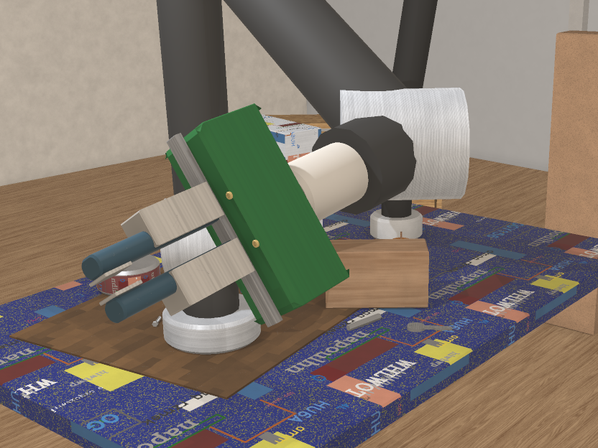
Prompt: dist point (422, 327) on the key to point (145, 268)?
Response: 372 mm

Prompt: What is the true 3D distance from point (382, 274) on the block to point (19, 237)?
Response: 2925 mm

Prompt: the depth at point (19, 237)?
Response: 3781 mm

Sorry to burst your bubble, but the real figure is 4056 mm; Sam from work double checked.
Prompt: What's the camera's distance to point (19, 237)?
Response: 4056 mm

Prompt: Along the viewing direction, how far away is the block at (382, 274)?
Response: 1214 mm

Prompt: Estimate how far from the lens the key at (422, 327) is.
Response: 1158 mm

